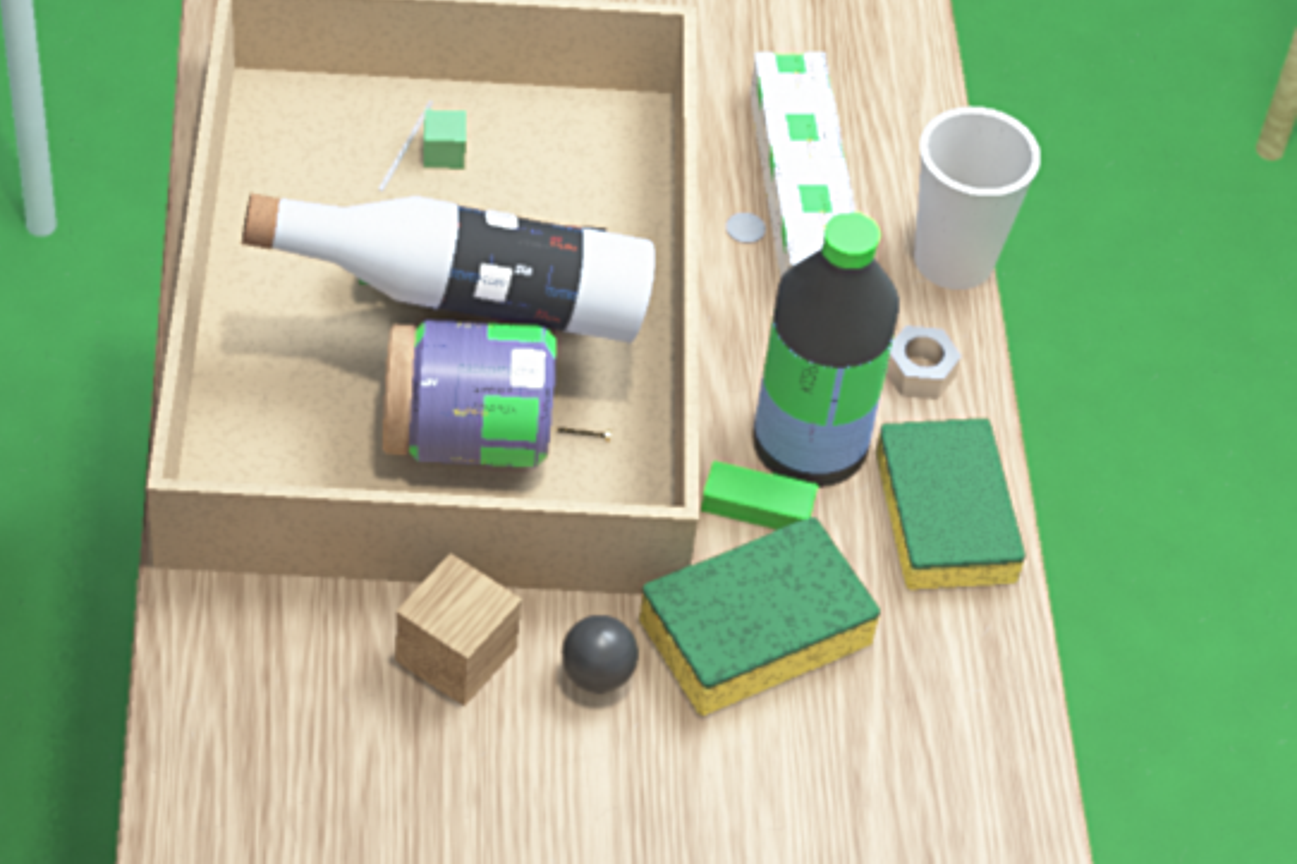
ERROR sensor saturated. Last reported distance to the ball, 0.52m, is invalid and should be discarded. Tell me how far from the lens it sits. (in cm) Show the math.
True span ~ 4.1 cm
Edges: (561, 654), (637, 654)
Apparent span = 637 - 561 = 76 px
Focal length ~ 2970 px
Distance = focal length * true span / apparent span = 2970 * 4.1 / 76 = 160.2 cm
